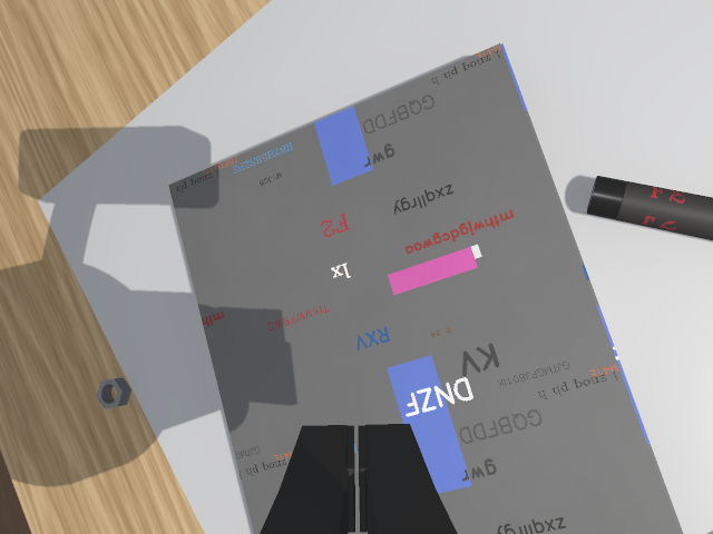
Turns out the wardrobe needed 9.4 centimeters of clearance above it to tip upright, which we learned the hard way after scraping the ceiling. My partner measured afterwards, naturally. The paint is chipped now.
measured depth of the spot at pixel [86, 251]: 29.1 centimeters
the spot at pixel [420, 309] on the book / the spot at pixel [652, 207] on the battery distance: 8.7 centimeters
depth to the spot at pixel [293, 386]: 22.7 centimeters
